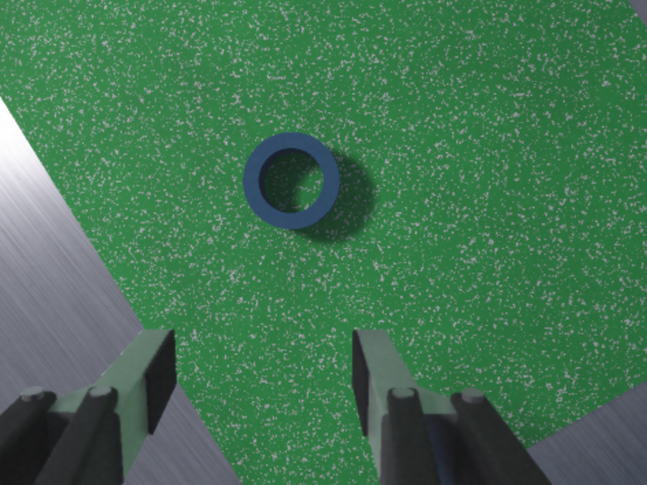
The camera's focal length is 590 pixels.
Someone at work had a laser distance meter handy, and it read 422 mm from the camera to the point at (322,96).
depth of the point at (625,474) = 422 mm
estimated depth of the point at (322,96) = 422 mm
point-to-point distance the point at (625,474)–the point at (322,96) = 336 mm
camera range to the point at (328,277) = 426 mm
